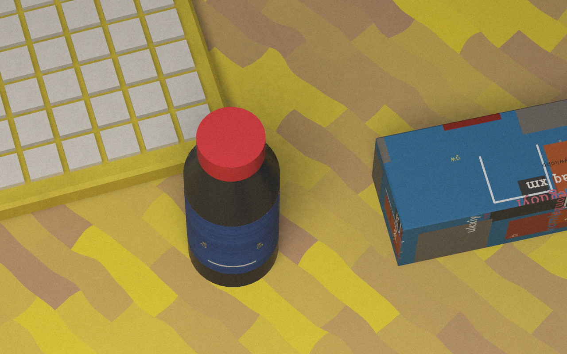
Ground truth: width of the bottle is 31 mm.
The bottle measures 31 mm across.
